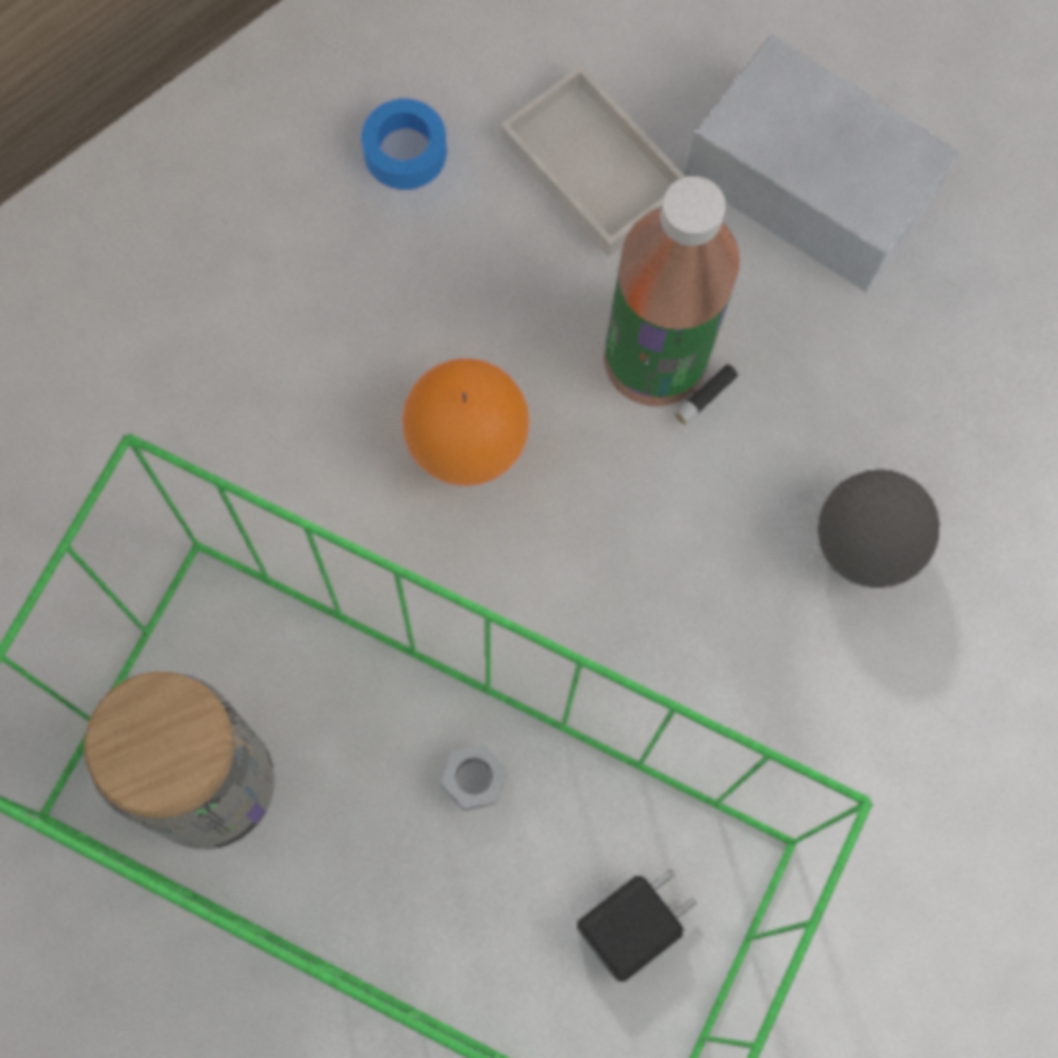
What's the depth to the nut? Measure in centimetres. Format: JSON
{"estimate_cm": 88.7}
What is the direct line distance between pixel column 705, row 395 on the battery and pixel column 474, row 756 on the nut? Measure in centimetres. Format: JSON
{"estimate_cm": 25.3}
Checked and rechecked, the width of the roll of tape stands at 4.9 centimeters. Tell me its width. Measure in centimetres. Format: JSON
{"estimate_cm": 4.9}
